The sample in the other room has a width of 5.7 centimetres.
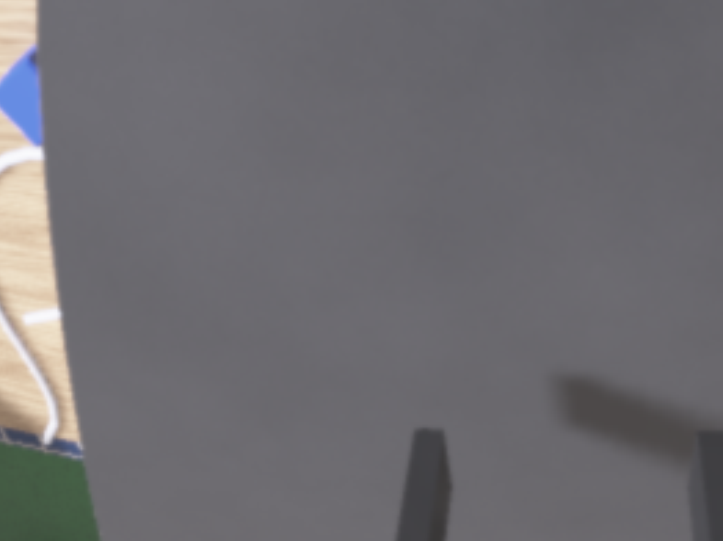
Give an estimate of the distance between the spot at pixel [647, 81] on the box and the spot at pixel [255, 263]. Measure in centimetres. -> Between the spot at pixel [647, 81] on the box and the spot at pixel [255, 263], the distance is 6.1 cm.
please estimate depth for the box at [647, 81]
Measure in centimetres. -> The z-distance from the camera to the box at [647, 81] is 9.3 cm.
